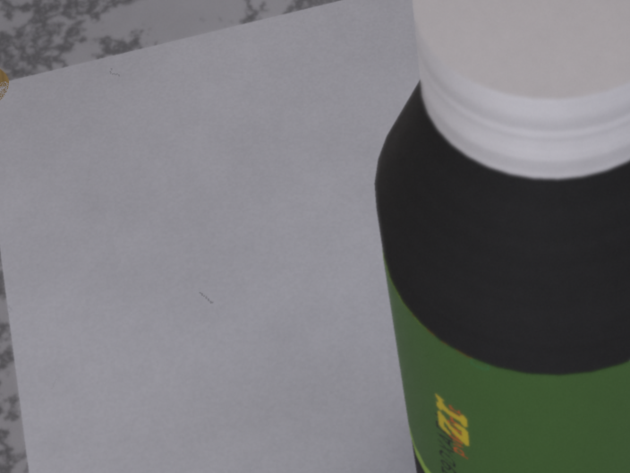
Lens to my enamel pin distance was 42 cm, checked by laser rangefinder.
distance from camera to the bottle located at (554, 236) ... 17 cm
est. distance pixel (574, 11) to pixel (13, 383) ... 172 cm
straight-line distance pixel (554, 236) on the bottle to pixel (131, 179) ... 14 cm
